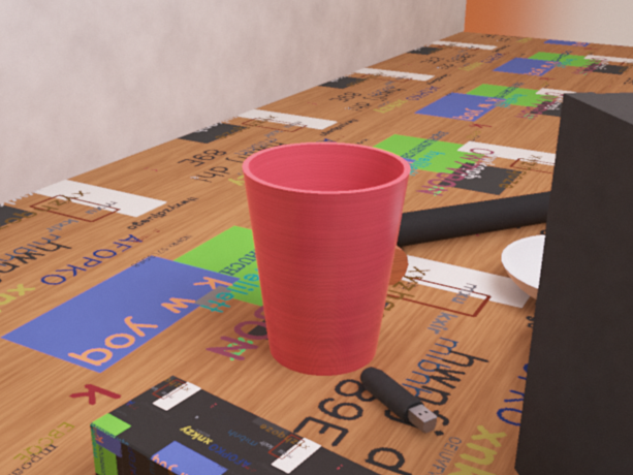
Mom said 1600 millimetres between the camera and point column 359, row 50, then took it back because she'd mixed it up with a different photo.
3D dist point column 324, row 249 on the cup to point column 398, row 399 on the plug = 81 millimetres
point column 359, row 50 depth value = 1196 millimetres
